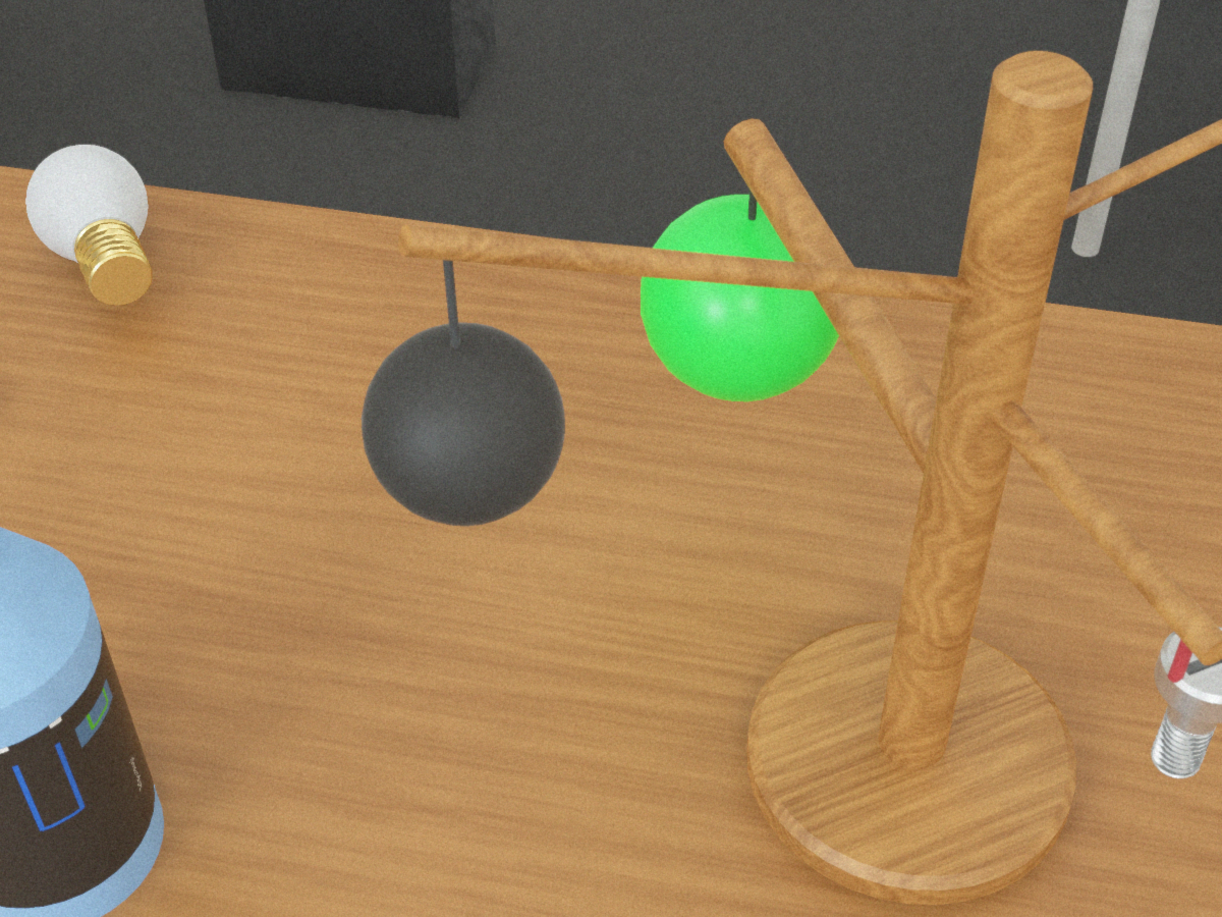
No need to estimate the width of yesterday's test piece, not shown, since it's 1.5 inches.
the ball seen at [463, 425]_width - 1.6 inches
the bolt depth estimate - 15.4 inches
